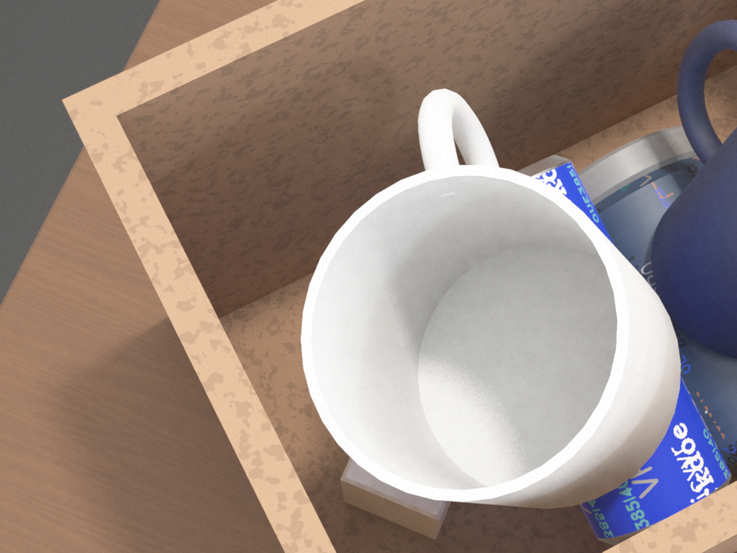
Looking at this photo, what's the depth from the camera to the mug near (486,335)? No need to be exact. About 20in
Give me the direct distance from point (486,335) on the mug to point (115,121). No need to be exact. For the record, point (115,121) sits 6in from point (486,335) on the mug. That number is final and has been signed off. 6in
